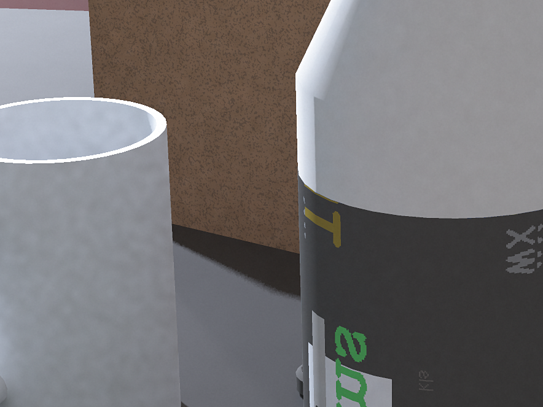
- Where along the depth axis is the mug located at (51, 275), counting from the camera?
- roughly 53.9 cm
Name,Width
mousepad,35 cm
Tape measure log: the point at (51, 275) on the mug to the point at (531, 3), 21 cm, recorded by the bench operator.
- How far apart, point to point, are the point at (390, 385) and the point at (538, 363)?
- roughly 3.2 cm
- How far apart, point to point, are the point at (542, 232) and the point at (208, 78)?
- roughly 35.7 cm
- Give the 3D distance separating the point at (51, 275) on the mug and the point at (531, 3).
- 21 cm
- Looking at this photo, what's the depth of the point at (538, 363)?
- roughly 39.6 cm
